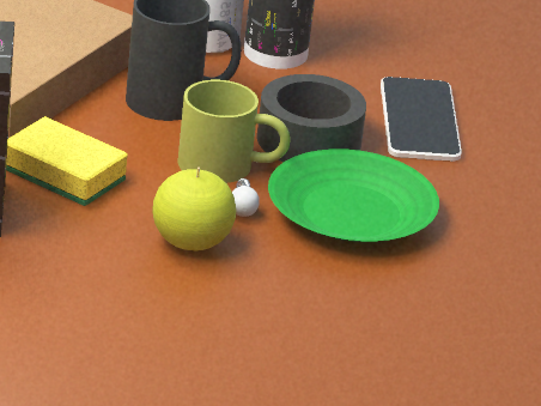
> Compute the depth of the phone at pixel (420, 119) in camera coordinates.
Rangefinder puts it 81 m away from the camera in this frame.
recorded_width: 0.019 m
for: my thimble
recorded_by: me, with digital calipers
About 2.86 m, going by the photo. Is 81 m a typo?
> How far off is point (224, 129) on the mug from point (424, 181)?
Approx. 0.21 m.
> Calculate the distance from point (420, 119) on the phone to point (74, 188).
Approx. 0.4 m.
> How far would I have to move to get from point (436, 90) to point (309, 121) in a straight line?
Approx. 0.21 m.
